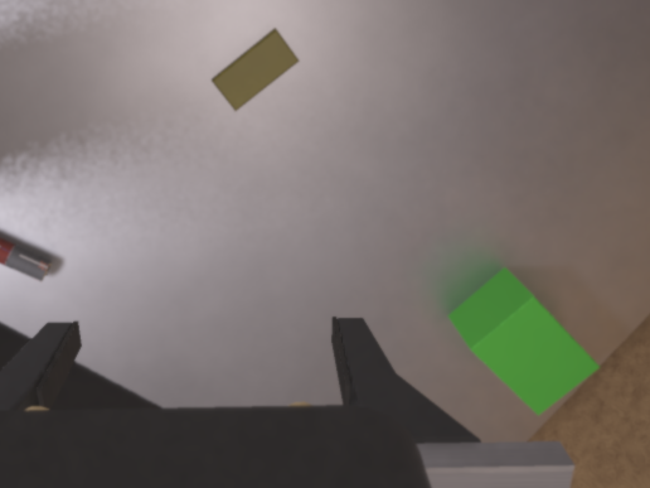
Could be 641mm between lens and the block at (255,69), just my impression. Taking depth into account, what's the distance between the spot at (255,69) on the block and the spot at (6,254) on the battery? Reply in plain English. About 182mm.
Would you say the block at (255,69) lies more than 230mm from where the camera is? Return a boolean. True
